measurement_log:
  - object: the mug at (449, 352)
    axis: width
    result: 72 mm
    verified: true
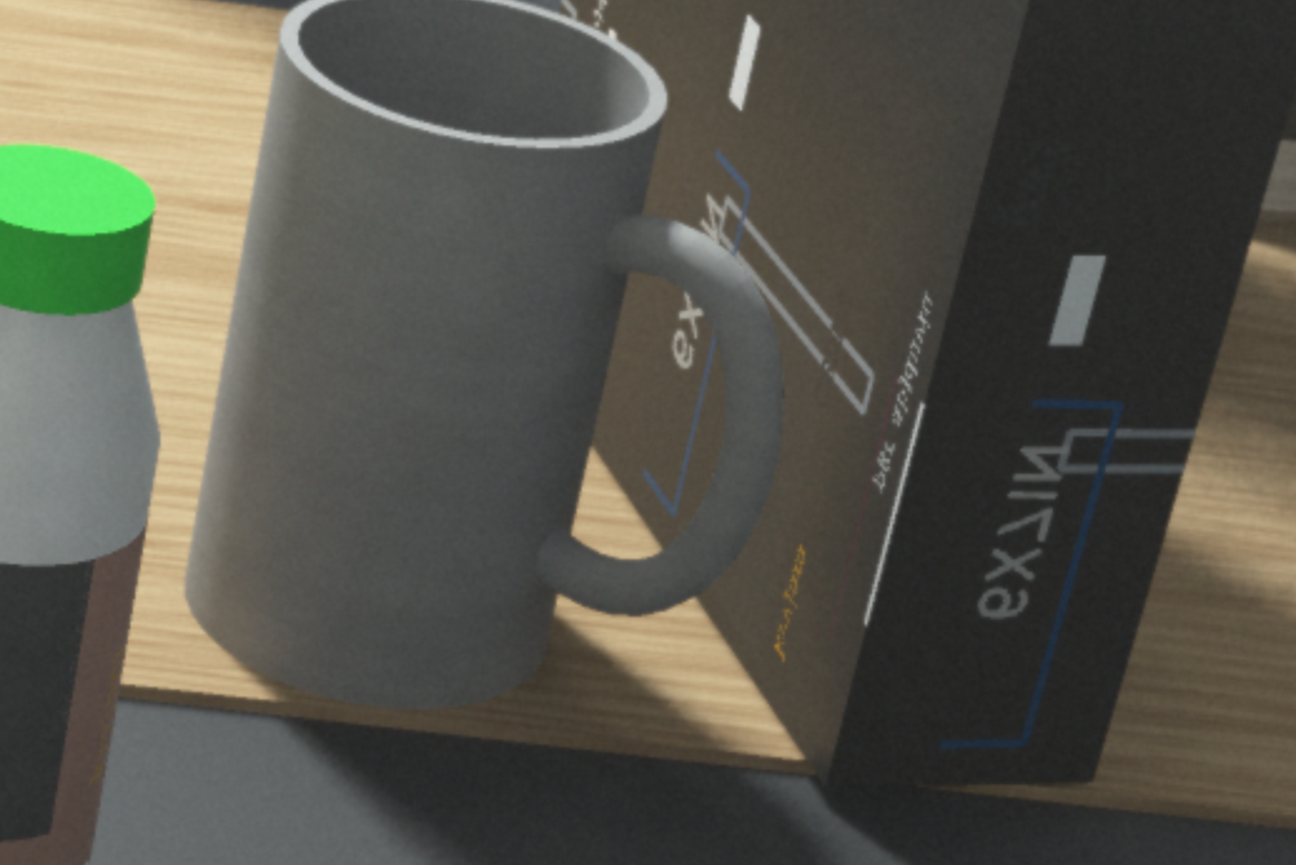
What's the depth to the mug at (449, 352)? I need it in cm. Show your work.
Real size ≈ 7.2 cm (from the question)
Opposite edges: (232, 316), (783, 412)
Apparent size = √((783 - 232)² + (412 - 316)²) = 559 px
Focal length ≈ 4210 px
Distance = focal length · real size / apparent size = 4210 · 7.2 / 559 = 54.2 cm
